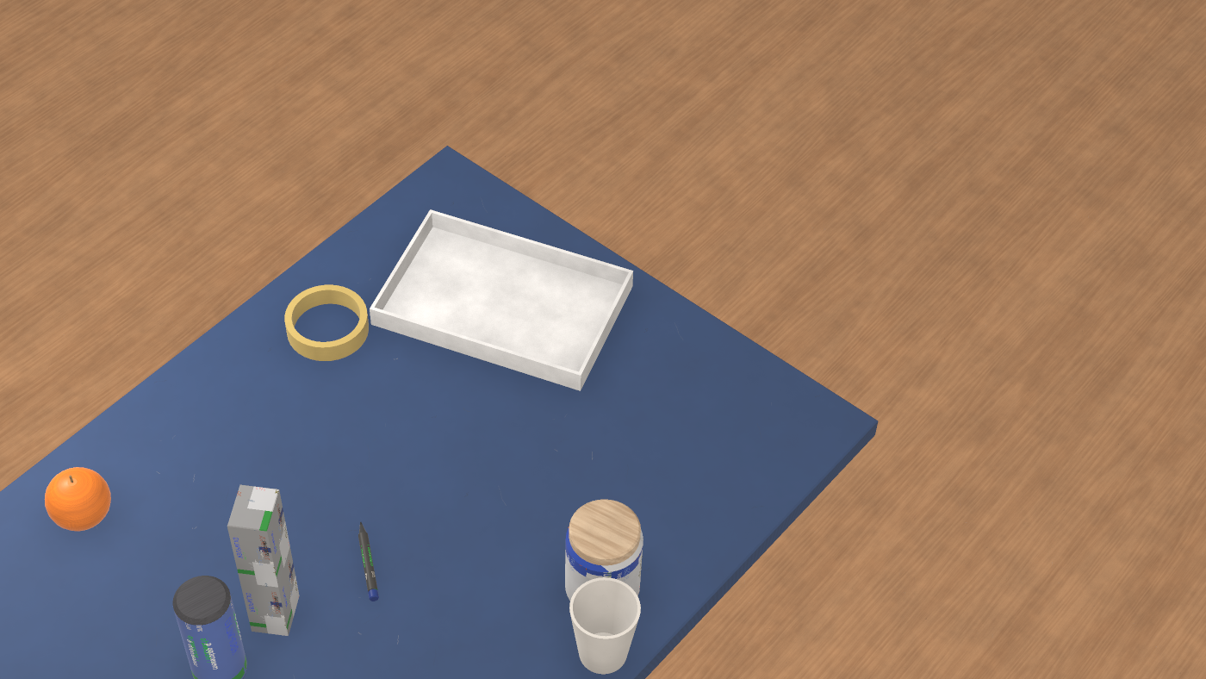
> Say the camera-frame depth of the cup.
Approx. 6.1 feet
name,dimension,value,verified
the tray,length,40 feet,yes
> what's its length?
About 0.9 feet, going by the photo. Is 40 feet a typo?
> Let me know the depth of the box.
Approx. 5.8 feet
